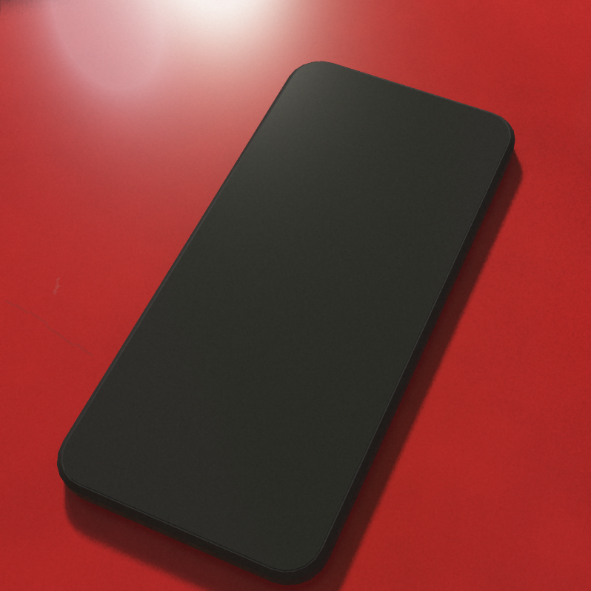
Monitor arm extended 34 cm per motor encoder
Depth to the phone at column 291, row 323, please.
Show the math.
True size ≈ 7.8 cm
Endpoints: (178, 256), (417, 365)
Size in the image = √((417 - 178)² + (365 - 256)²) = 263 px
Focal length ≈ 1020 px
Distance = focal length × true size / size in the image = 1020 × 7.8 / 263 = 30.3 cm
